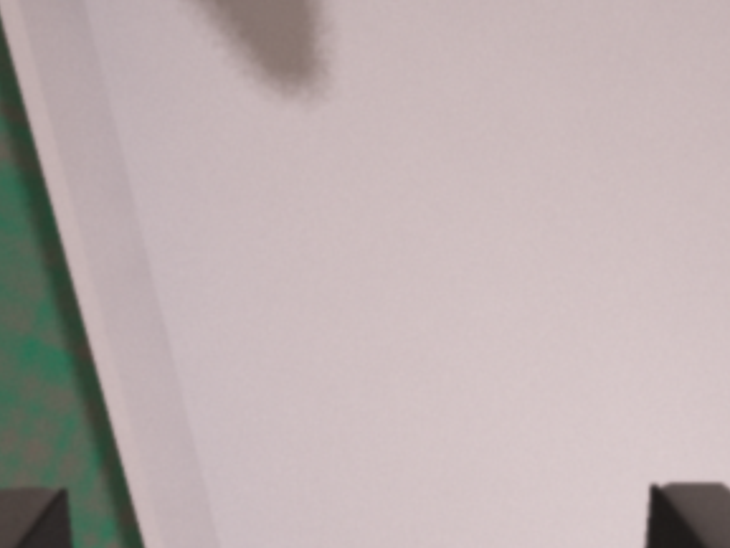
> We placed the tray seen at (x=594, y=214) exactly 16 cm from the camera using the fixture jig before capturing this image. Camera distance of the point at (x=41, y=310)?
16.6 cm from the camera.
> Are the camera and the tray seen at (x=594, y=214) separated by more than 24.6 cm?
no
